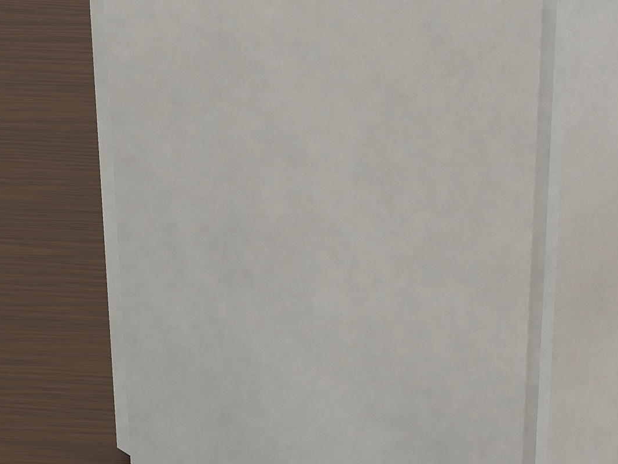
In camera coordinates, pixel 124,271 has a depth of 60.5 centimeters.
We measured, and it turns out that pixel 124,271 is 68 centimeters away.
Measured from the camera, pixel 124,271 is 68 centimeters away.
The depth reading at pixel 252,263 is 62.8 centimeters.
